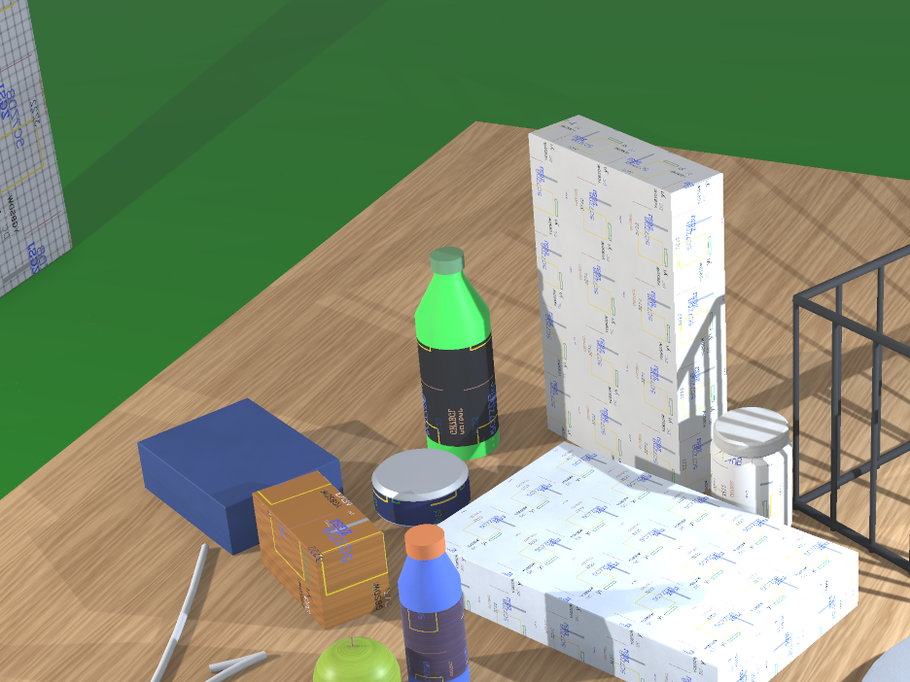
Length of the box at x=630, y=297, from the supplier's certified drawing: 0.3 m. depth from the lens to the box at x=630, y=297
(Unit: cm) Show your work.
Physical size ~ 30.0 cm (given)
Edges: (625, 134), (631, 466)
Size in the image = sqrt((631 - 625)**2 + (466 - 134)**2) = 332 px
Focal length ~ 2200 px
Depth = focal length * physical size / size in the image = 2200 * 30.0 / 332 = 198.8 cm
